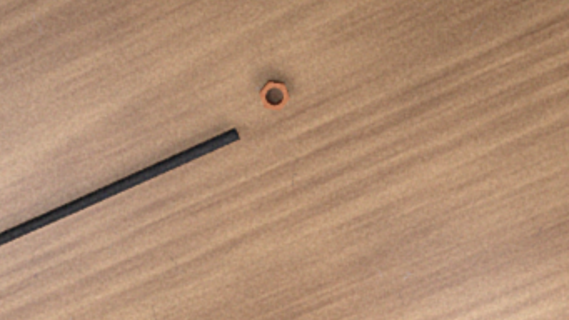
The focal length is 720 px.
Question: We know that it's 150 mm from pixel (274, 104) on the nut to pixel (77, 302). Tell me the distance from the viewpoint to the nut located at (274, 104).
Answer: The camera is 346 mm from the nut located at (274, 104).

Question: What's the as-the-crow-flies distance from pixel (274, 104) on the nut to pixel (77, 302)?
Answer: The answer is 150 mm.

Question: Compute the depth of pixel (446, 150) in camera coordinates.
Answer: 359 mm.

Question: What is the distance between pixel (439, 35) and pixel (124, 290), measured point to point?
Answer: 207 mm

